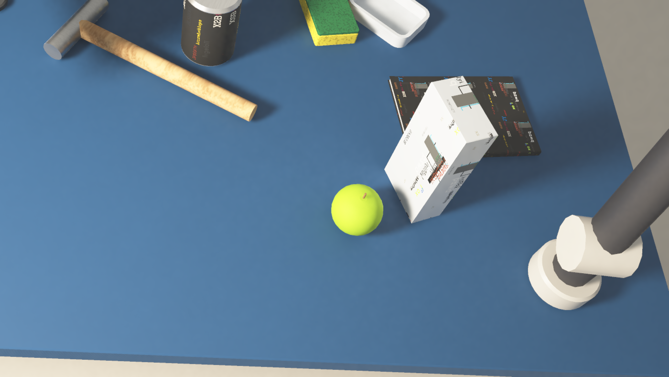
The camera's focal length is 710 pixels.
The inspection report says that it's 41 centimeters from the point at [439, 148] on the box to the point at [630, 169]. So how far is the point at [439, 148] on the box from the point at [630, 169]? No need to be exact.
I get 41 centimeters.
